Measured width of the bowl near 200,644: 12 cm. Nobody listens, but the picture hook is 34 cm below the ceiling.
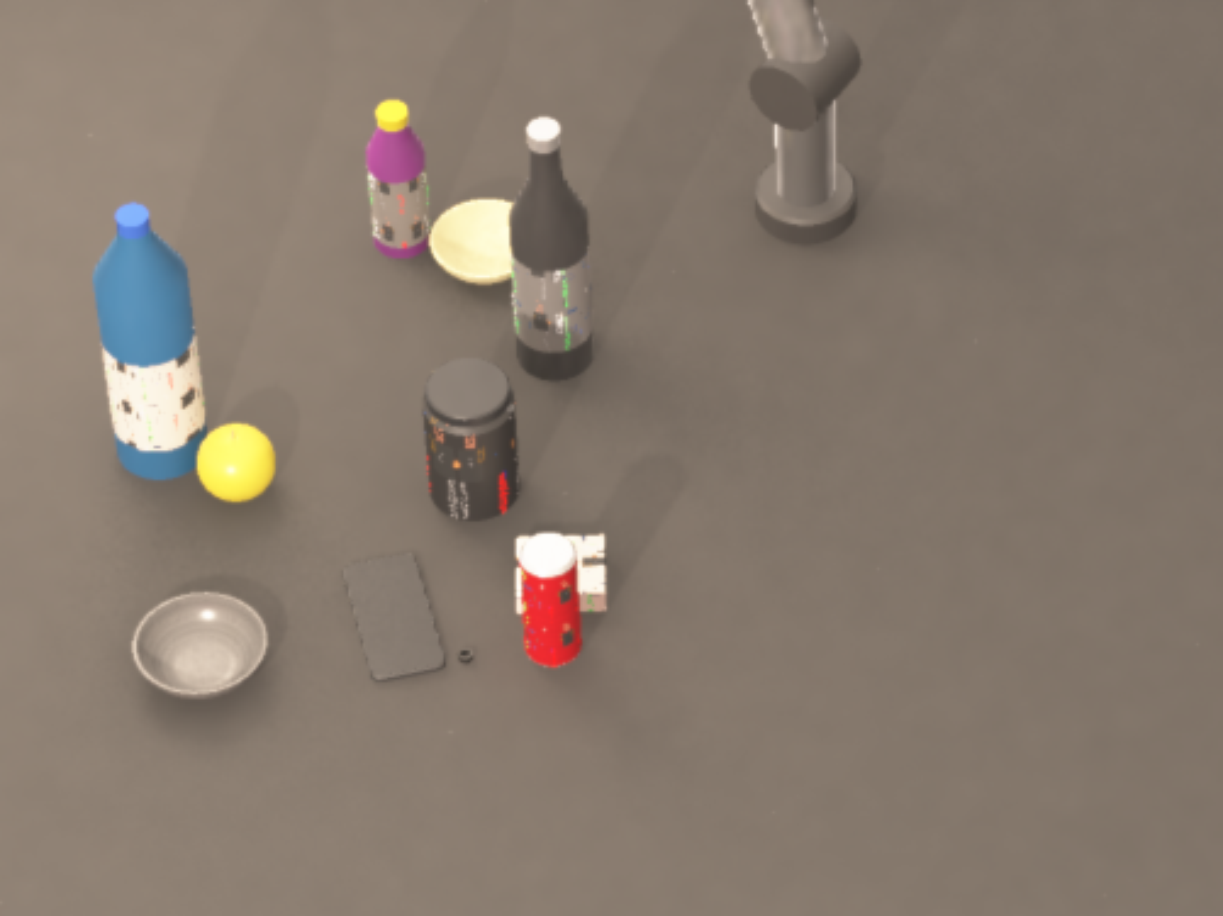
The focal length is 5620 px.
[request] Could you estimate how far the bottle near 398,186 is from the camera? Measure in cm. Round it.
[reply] 542 cm
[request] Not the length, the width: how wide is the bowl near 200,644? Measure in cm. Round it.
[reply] 12 cm
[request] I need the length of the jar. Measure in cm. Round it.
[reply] 16 cm
